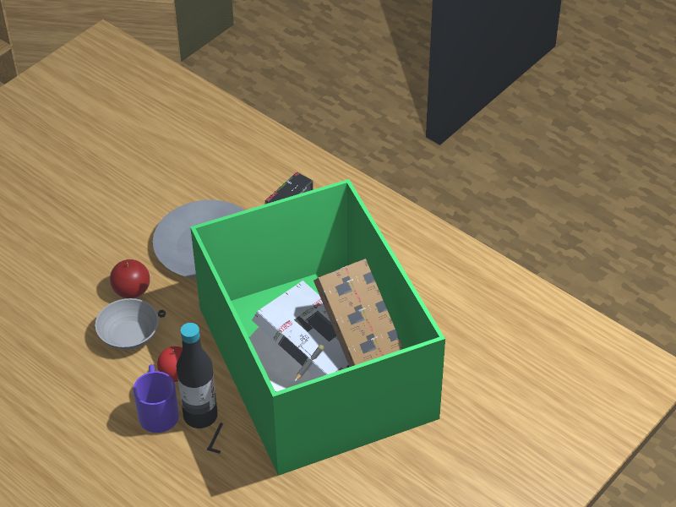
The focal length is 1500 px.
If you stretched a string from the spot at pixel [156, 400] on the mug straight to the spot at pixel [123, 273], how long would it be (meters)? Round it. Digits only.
0.3

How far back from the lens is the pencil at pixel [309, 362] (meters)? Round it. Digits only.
2.6

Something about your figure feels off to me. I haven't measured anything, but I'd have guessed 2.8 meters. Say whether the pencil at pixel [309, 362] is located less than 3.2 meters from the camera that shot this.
Yes.

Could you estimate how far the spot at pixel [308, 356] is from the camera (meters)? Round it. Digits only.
2.6

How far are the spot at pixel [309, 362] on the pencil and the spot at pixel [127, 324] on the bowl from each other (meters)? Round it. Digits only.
0.4

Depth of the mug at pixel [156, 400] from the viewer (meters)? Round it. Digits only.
2.6

